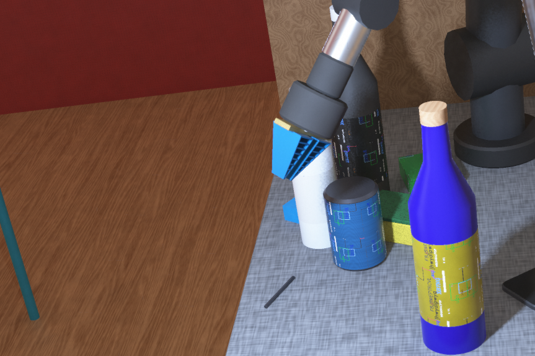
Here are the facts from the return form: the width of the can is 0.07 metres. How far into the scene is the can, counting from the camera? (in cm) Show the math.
Physical size = 7.0 cm (as stated)
Opposite edges: (328, 227), (382, 220)
Size in the image = sqrt((382 - 328)^2 + (227 - 220)^2) = 54 px
Focal length: about 1150 px
Distance from the camera = focal length * physical size / size in the image = 1150 * 7.0 / 54 = 149.1 cm
